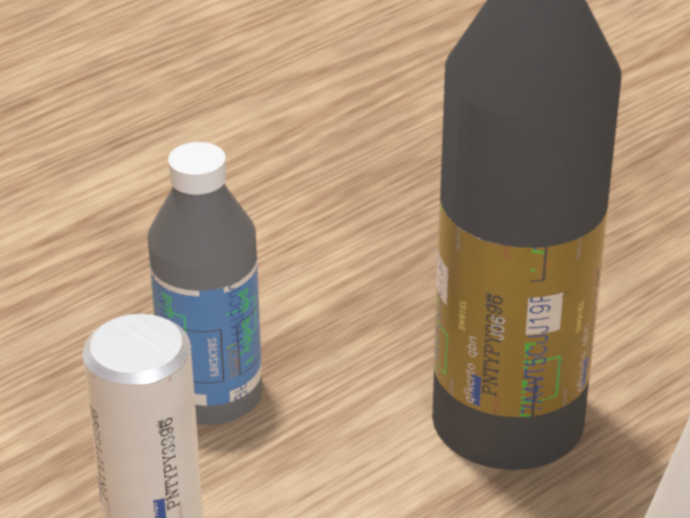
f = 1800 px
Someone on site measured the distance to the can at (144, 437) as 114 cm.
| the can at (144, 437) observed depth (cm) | 114 |
